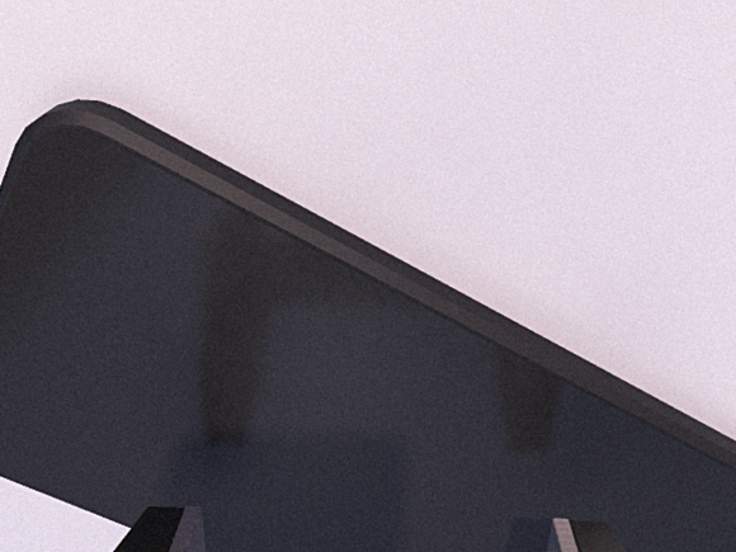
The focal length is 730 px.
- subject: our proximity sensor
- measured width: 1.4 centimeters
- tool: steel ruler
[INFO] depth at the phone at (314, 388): 11.2 centimeters
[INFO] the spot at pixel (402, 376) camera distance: 11 centimeters
